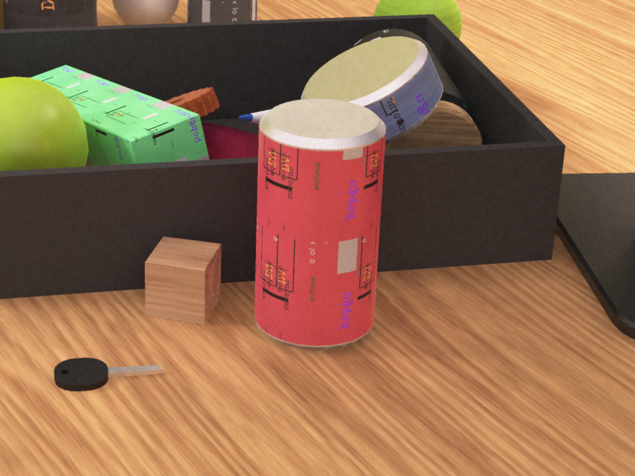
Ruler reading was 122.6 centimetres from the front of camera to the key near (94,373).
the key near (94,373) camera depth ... 122.6 centimetres
